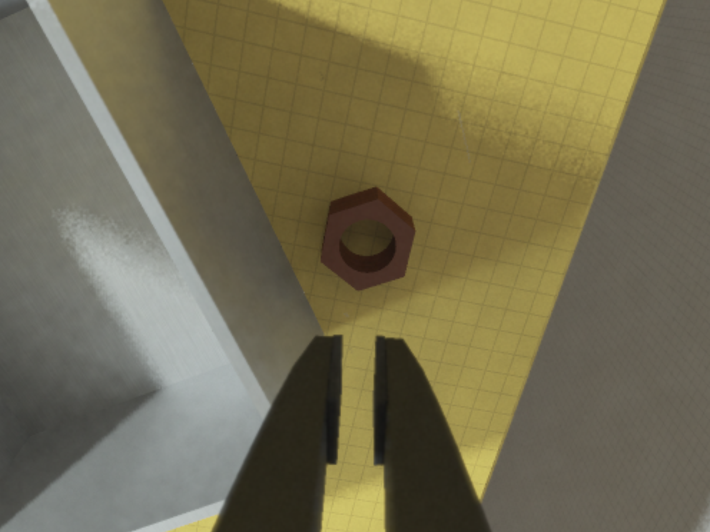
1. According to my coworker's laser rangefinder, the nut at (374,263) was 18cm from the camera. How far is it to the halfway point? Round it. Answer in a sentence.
Going by the figure you gave, it's 9cm.
